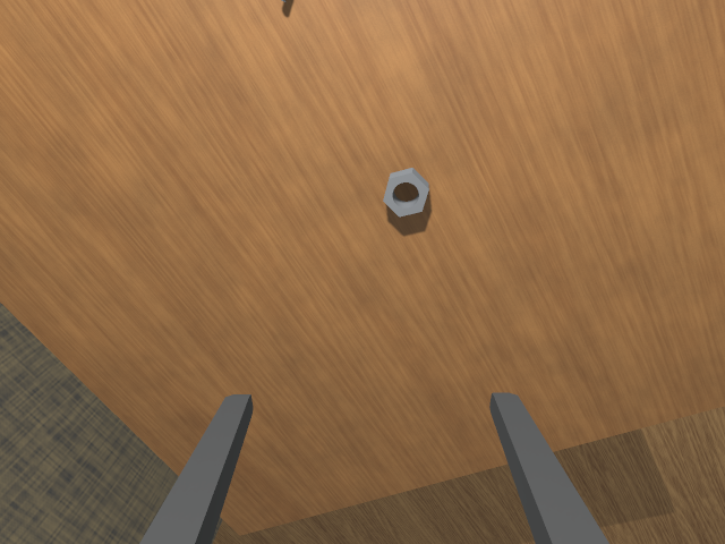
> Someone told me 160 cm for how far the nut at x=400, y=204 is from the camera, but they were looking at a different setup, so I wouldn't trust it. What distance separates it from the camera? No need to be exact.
about 35 cm
